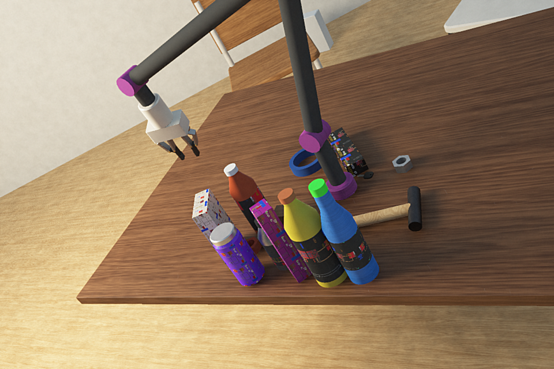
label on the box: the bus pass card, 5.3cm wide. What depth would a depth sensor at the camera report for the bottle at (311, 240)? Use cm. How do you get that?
Real span ~ 5.8 cm
Edges: (295, 246), (322, 230)
Span in pixels = sqrt((322 - 295)**2 + (246 - 230)**2) = 31 px
Focal length ~ 550 px
Distance = focal length * real span / span in pixels = 550 * 5.8 / 31 = 102.9 cm
